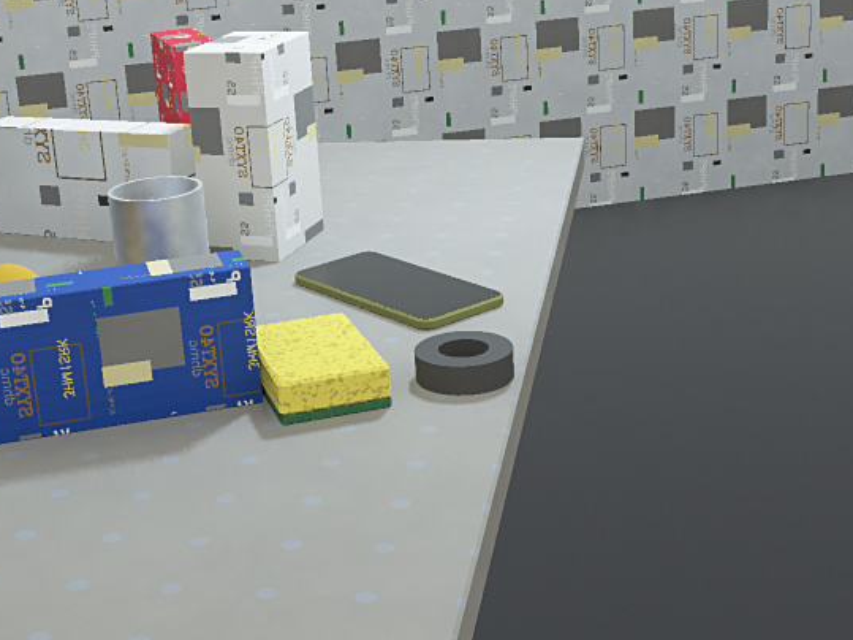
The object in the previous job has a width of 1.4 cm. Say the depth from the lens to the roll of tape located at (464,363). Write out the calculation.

Real size ≈ 6.0 cm
Opposite edges: (415, 363), (513, 363)
Apparent size = 513 - 415 = 98 px
Focal length ≈ 1540 px
Distance = focal length * real size / apparent size = 1540 * 6.0 / 98 = 94.3 cm
